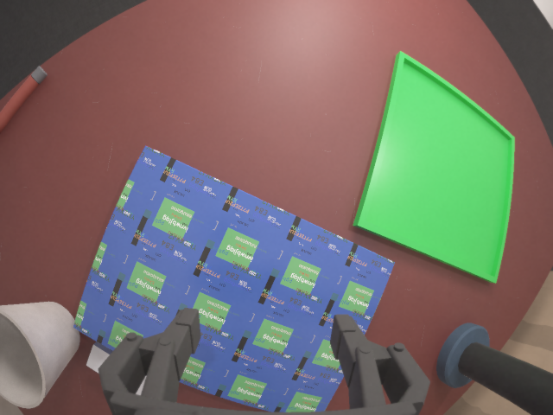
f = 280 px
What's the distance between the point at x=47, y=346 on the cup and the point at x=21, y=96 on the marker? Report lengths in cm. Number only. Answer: 26.5
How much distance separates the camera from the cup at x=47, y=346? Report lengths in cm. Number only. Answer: 14.9
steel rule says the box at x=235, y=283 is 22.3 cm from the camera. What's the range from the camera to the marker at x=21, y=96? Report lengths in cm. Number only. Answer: 20.9
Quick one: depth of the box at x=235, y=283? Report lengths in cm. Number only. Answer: 22.3
